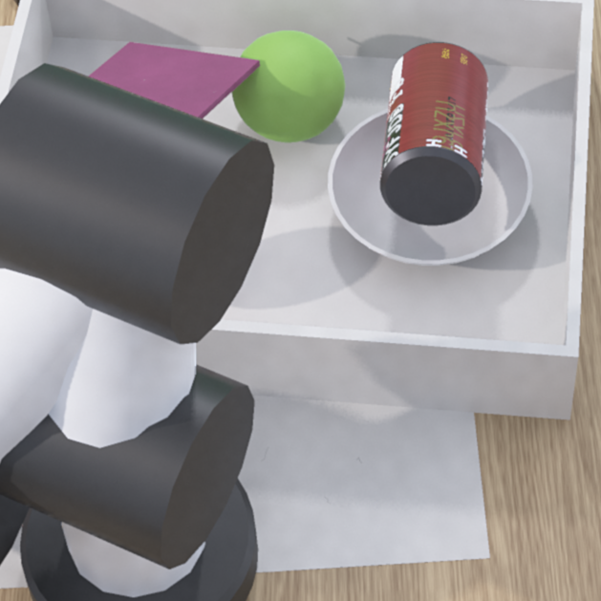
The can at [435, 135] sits 131 cm from the camera.
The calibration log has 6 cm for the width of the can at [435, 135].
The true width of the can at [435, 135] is 6 cm.
